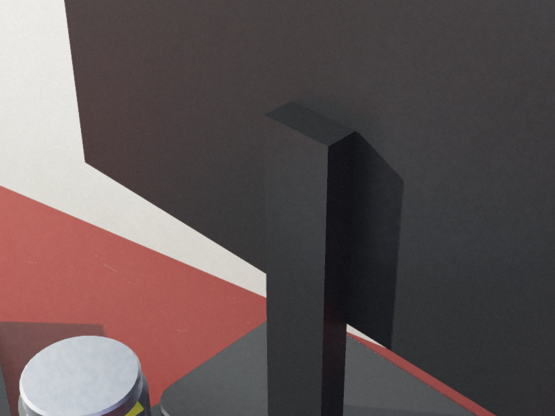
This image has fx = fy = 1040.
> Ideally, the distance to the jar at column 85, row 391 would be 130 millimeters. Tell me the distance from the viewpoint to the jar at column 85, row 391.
671 millimeters
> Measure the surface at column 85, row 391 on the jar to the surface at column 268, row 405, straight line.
181 millimeters
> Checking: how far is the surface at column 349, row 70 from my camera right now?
625 millimeters
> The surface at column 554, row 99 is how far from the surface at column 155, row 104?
354 millimeters
